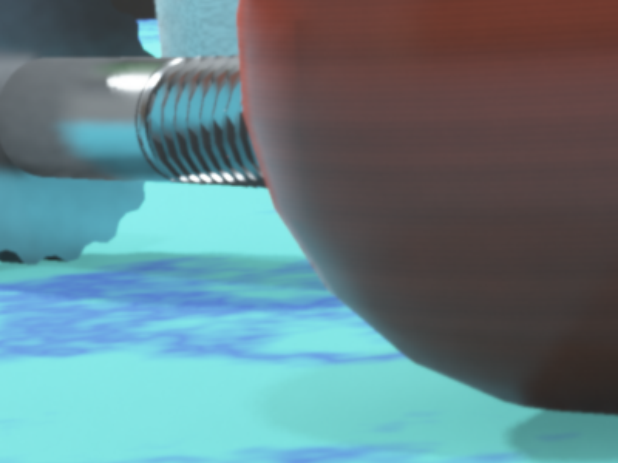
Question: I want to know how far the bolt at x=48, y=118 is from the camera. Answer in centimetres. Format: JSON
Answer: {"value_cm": 39.5}

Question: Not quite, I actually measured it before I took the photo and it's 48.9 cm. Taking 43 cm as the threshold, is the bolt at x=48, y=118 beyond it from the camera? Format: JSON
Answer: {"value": true}

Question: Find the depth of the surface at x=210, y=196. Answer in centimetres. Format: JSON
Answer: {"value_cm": 61.2}

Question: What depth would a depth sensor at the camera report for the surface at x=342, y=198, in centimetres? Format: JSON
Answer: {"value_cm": 30.7}

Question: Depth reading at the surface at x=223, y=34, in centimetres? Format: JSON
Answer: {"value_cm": 65}

